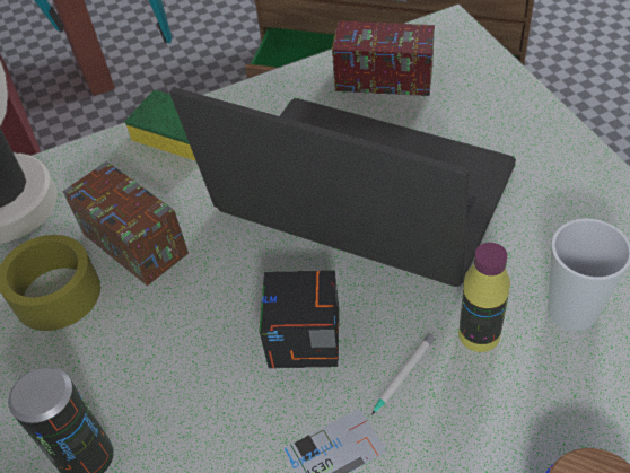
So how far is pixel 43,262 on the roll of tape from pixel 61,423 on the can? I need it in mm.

292 millimeters.

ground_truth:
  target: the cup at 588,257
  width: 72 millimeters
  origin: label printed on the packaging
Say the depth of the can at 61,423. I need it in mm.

707 millimeters.

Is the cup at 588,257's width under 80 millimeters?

Yes.

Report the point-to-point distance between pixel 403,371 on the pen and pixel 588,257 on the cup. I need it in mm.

240 millimeters.

